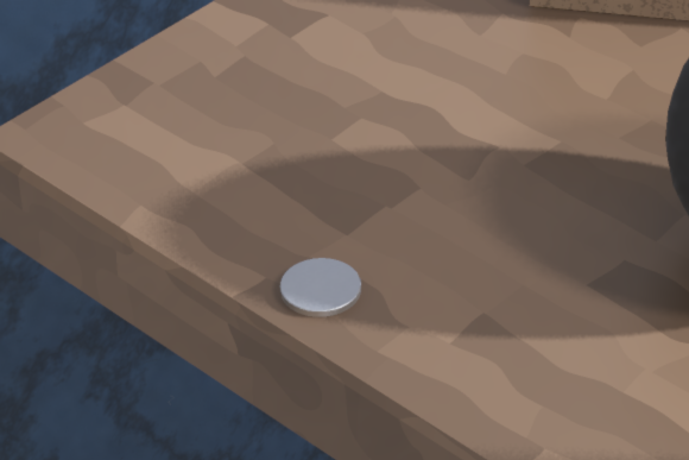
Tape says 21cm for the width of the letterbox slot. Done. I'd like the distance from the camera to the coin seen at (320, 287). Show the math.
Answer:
Actual span ≈ 1.8 cm
Endpoints: (280, 287), (360, 287)
Apparent span = 360 − 280 = 80 px
Focal length ≈ 2220 px
Depth = focal length × actual span / apparent span = 2220 × 1.8 / 80 = 50.0 cm
